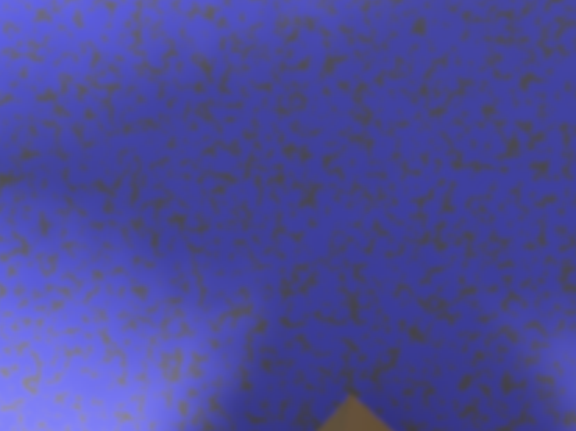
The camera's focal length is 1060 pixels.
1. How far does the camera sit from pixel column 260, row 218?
The distance between the lens and pixel column 260, row 218 is 144 millimetres.
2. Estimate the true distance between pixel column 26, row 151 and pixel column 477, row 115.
Straight-line distance, pixel column 26, row 151 to pixel column 477, row 115: 62 millimetres.
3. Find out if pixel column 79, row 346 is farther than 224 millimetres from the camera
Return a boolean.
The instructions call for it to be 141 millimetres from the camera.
False
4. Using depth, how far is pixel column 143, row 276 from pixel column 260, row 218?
Straight-line distance, pixel column 143, row 276 to pixel column 260, row 218: 18 millimetres.
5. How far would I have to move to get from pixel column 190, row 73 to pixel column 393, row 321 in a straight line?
A string stretched from pixel column 190, row 73 to pixel column 393, row 321 would measure 43 millimetres.
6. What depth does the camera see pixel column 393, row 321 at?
The range from the camera to pixel column 393, row 321 is 143 millimetres.
